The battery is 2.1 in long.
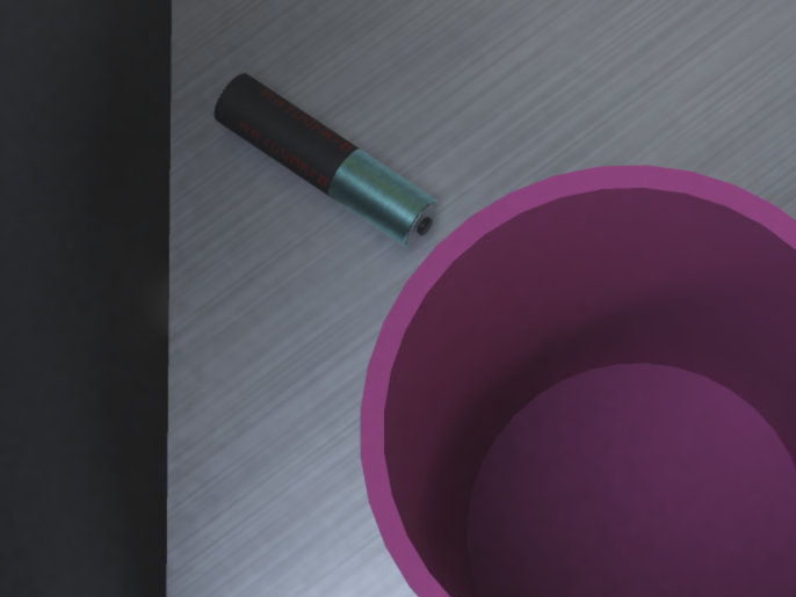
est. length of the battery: 2.1 in.
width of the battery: 0.5 in.
